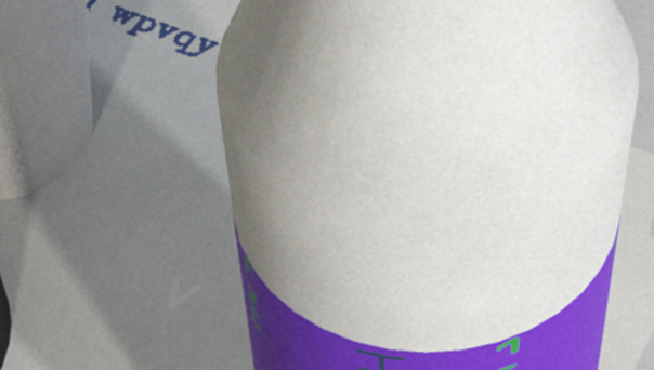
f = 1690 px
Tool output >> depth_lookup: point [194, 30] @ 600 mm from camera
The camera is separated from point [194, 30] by 600 mm.
